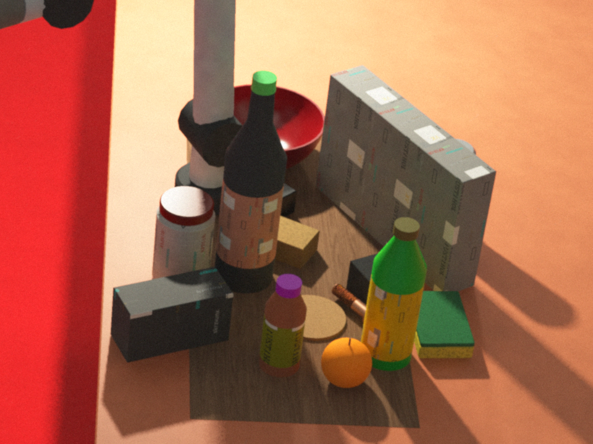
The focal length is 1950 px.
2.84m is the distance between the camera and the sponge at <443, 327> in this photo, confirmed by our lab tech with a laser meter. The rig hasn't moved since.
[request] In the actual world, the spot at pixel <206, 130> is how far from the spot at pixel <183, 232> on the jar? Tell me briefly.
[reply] Straight line: 0.22m.
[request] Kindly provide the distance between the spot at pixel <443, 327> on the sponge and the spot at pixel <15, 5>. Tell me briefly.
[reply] I get 0.77m.
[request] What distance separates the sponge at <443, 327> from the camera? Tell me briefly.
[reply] The camera is 2.84m from the sponge at <443, 327>.
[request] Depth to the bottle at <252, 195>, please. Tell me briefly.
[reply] That's 2.8m.
